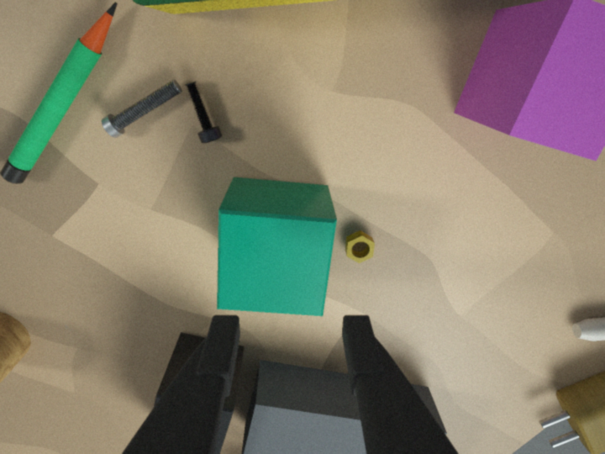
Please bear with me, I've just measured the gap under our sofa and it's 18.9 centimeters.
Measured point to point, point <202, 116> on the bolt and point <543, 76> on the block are 12.3 centimeters apart.
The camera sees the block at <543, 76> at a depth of 12.5 centimeters.
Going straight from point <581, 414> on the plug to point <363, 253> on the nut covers 15.3 centimeters.
